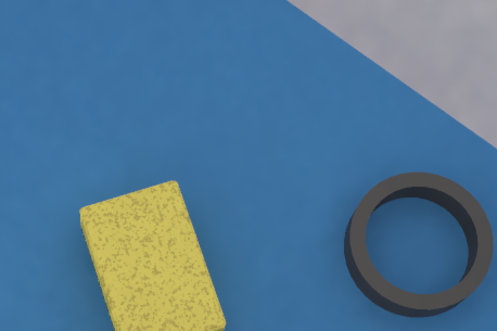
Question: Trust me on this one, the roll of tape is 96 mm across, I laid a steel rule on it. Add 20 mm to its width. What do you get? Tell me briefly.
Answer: Going by the figure you gave, it's 116 mm.

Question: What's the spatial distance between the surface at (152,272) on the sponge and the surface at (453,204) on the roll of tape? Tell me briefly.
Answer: 217 mm

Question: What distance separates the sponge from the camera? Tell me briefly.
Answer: 830 mm.

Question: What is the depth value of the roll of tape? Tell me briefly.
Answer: The camera is 867 mm from the roll of tape.

